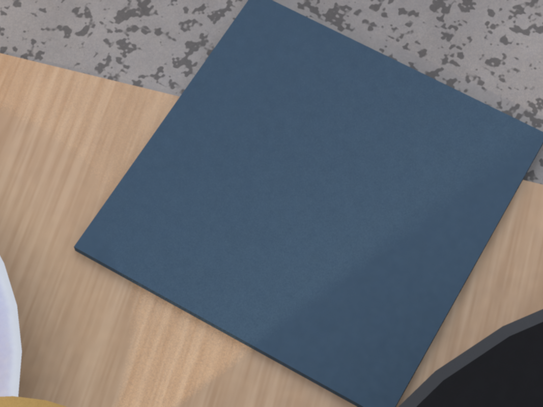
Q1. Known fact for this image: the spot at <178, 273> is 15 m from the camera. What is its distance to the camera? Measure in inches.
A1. About 15 inches, going by the photo. Is 15 m a typo?

